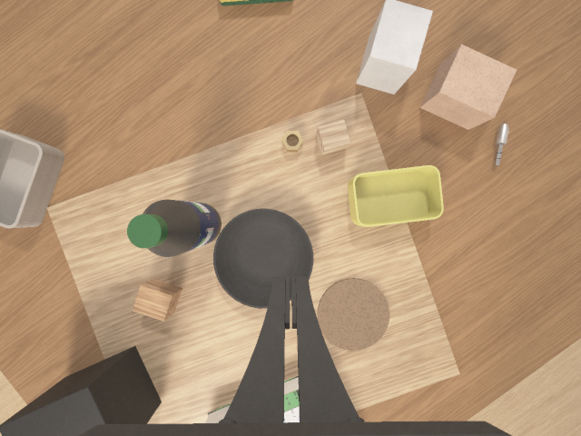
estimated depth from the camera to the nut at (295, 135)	14.4 in
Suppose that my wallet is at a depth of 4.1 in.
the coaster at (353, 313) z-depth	14.8 in
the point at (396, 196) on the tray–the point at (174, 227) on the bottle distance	11.3 in
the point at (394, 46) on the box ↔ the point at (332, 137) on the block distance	4.7 in
